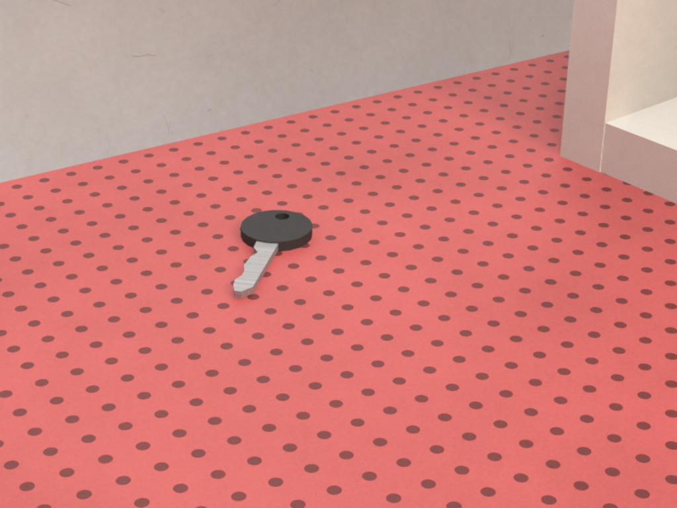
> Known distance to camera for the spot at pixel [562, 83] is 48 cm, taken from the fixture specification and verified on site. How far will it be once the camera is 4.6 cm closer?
It works out to 43.4 cm.
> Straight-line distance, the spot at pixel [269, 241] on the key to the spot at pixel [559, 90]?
It comes to 15.5 cm.
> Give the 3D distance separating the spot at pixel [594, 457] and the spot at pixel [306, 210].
I get 13.2 cm.
